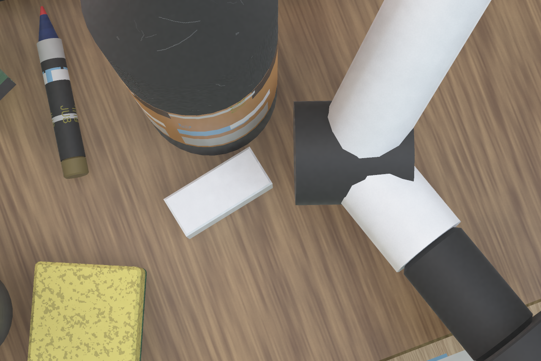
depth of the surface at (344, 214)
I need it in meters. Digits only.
0.699
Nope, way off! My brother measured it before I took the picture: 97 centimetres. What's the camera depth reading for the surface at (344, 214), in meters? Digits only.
0.97
